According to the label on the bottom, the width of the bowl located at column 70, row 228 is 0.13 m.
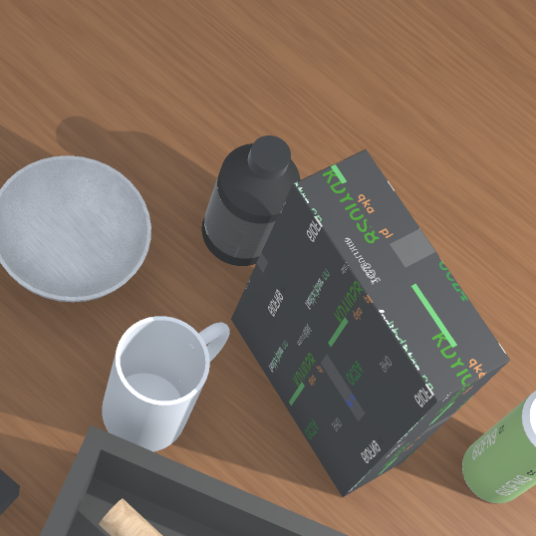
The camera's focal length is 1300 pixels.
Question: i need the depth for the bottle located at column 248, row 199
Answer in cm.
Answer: ~102.9 cm

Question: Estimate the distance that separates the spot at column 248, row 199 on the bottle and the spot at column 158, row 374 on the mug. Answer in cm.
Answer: ~16.1 cm

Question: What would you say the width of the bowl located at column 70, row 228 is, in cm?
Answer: 13 cm

